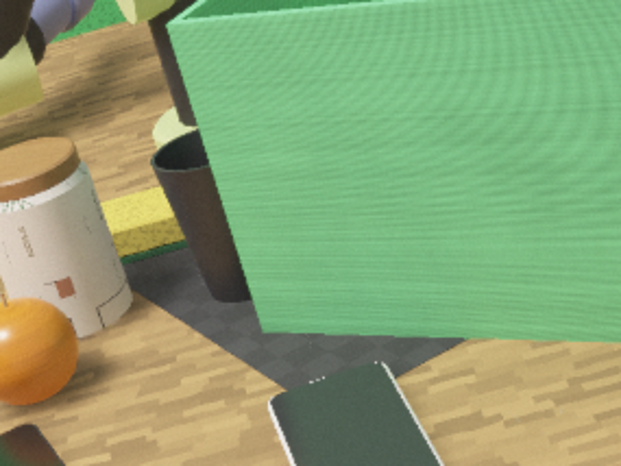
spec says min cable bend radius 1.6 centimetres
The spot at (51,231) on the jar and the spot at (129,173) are 32.2 centimetres apart.
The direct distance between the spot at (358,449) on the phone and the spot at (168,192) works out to 27.8 centimetres.
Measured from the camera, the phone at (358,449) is 100.1 centimetres away.
